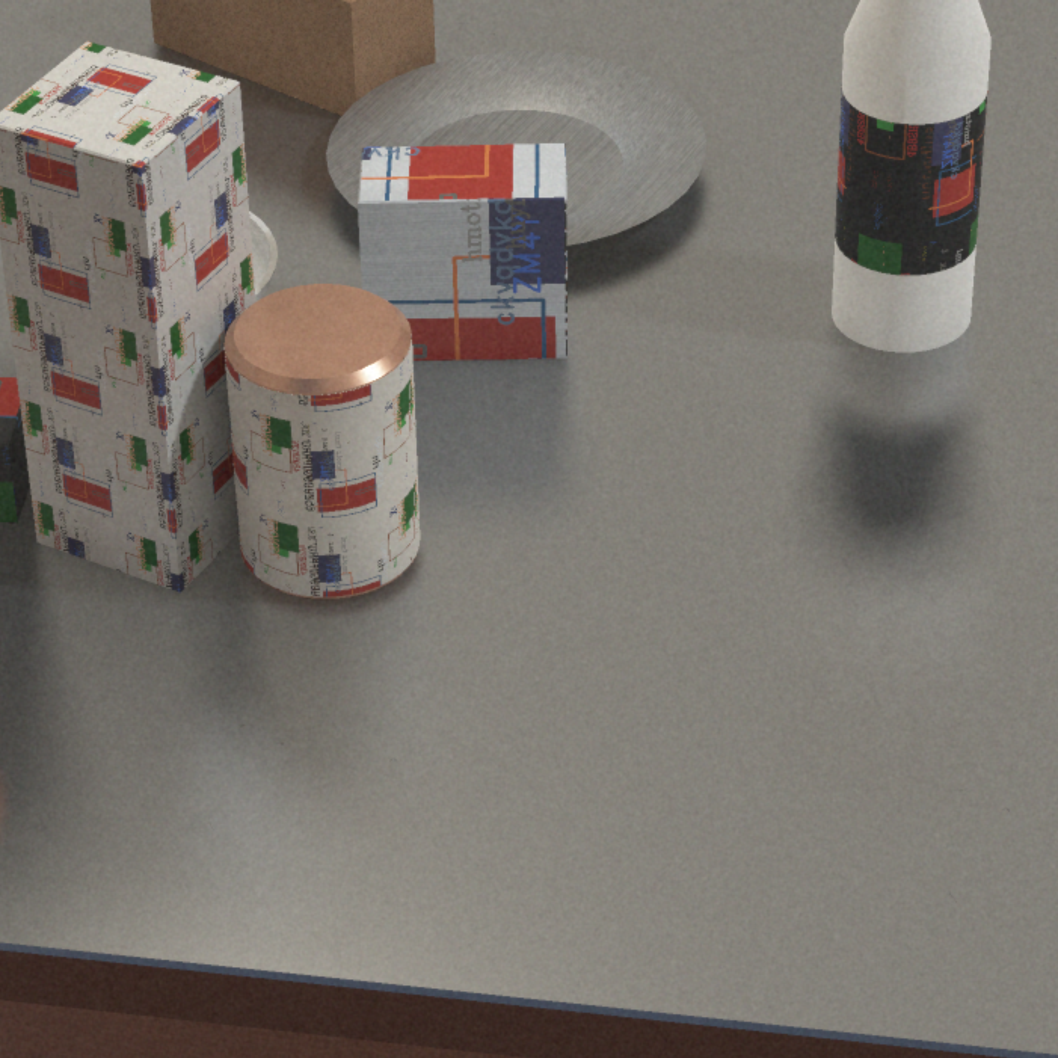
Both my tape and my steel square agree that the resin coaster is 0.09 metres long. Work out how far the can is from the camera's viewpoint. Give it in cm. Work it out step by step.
Real size ≈ 12.7 cm
Edge pixels: (316, 284), (329, 599)
Apparent size = √((329 − 316)² + (599 − 284)²) = 315 px
Focal length ≈ 3600 px
Depth = focal length × real size ÷ apparent size = 3600 × 12.7 ÷ 315 = 145.1 cm
